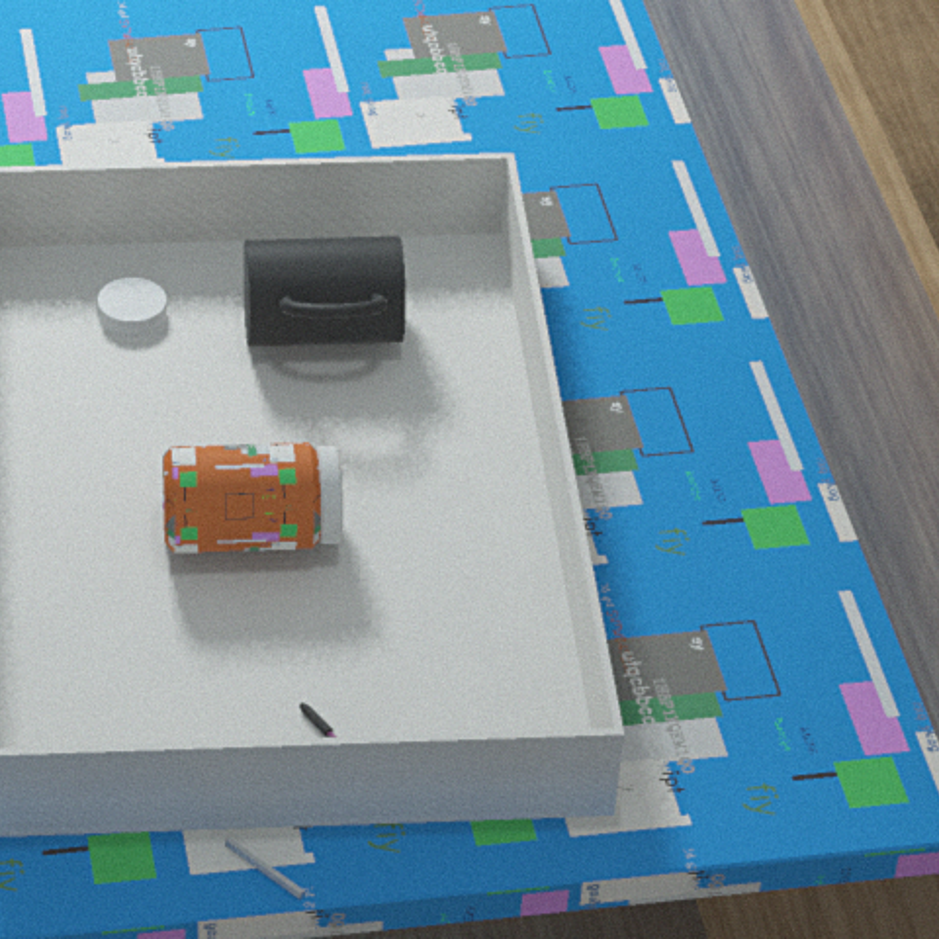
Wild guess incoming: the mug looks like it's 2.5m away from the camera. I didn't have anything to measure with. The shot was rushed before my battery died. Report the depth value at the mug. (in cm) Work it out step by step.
Actual span ~ 7.5 cm
Endpoints: (323, 239), (326, 343)
Span in pixels = sqrt((326 - 323)**2 + (343 - 239)**2) = 104 px
Focal length ~ 3590 px
Distance from the camera = focal length * actual span / span in pixels = 3590 * 7.5 / 104 = 258.9 cm
